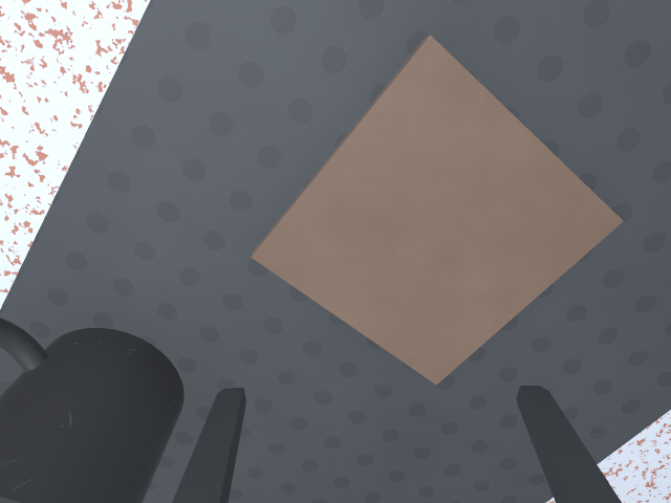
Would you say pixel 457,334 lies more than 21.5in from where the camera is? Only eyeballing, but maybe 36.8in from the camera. No
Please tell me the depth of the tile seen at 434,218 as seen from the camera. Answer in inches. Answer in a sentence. The depth of the tile seen at 434,218 is 6.9in.
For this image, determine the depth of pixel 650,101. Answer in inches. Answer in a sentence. Relative to the camera, pixel 650,101 sits at a depth of 6.4in.
